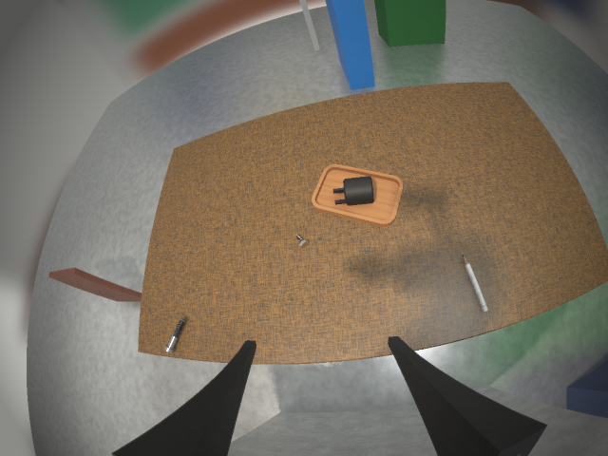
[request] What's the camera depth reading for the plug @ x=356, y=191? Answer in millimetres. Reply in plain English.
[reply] Around 380 mm.
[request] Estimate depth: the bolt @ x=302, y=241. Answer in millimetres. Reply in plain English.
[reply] Depth: 401 mm.
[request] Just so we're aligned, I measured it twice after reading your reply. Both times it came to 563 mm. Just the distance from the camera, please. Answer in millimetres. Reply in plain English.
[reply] The stated value is 563 mm.
